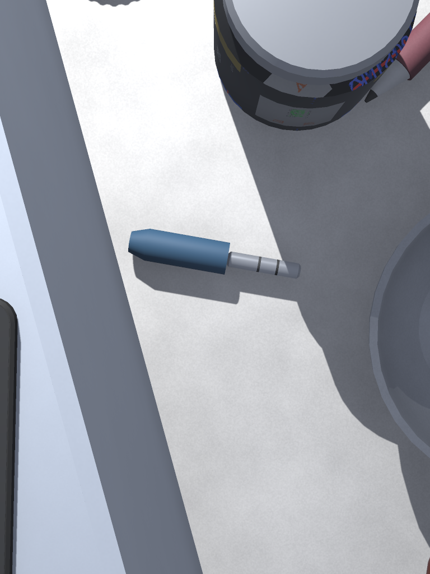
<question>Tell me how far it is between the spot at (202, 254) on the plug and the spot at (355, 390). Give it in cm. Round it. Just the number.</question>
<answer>9</answer>
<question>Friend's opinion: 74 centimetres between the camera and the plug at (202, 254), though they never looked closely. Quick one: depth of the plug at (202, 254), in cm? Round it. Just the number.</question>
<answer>37</answer>
